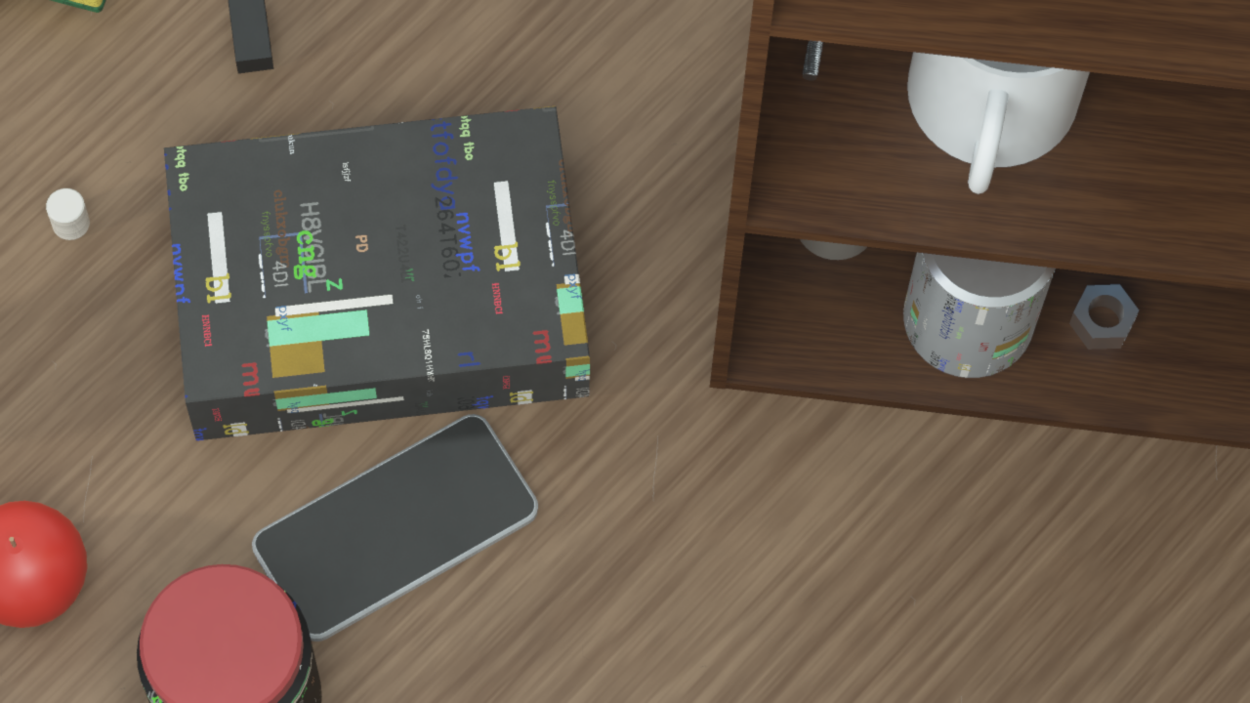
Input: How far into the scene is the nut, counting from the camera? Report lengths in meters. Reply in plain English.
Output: The nut has a depth from the camera of 1.9 m.
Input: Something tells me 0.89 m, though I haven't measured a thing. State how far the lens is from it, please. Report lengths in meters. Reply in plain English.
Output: The z-distance from the camera to the nut is 1.9 m.
